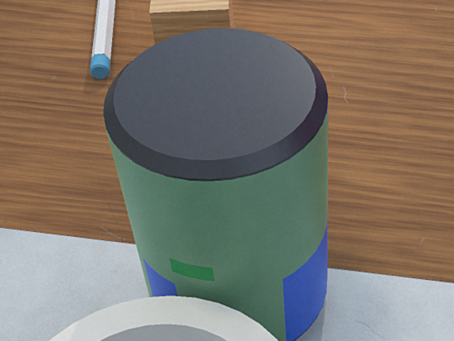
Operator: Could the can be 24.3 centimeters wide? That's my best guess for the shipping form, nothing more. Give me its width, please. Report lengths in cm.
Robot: Just about 7 cm.
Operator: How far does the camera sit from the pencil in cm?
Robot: Looks like 46.7 cm.
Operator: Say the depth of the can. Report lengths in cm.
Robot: The depth is 25.4 cm.
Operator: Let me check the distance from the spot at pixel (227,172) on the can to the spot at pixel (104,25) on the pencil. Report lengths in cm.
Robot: Looks like 24.9 cm.
